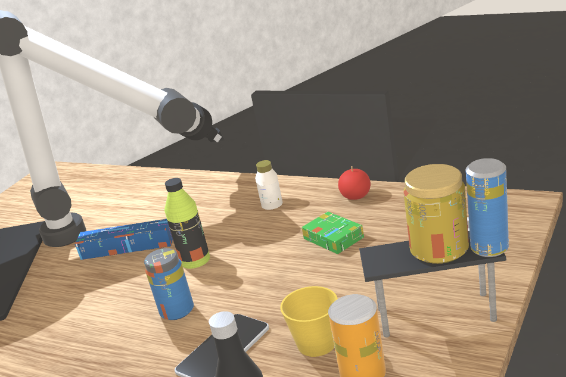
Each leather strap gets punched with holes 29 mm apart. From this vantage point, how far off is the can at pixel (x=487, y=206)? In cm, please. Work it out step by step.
Real size: about 5.1 cm
Edges: (468, 208), (507, 207)
Size in the image = sqrt((507 - 468)^2 + (208 - 207)^2) = 39 px
Focal length: about 770 px
Depth = focal length * real size / size in the image = 770 * 5.1 / 39 = 100.7 cm
